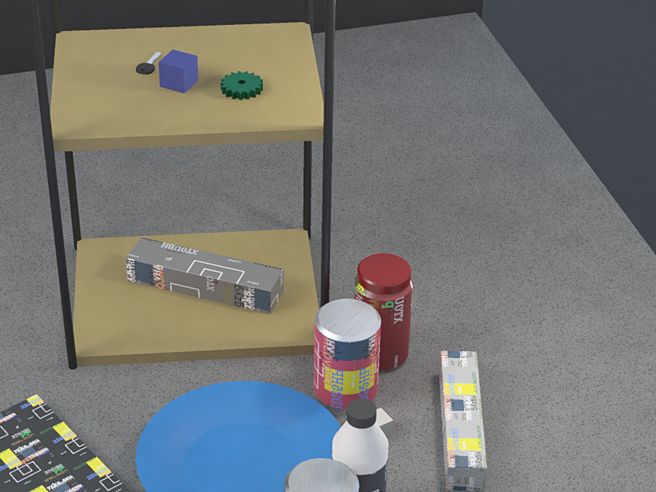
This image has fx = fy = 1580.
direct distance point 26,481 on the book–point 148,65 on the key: 0.48 m
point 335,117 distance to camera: 2.29 m
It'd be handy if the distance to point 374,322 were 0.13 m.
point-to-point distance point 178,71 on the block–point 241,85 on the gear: 0.07 m
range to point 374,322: 1.76 m
